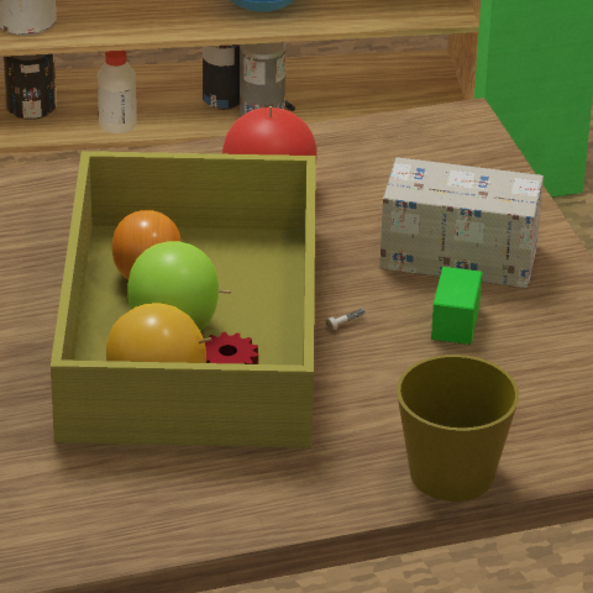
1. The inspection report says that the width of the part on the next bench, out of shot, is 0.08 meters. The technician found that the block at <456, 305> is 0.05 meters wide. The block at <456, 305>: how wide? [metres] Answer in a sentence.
For the block at <456, 305>, the width is 0.05 meters.
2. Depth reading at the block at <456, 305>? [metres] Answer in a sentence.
The block at <456, 305> has a depth from the camera of 2.81 meters.
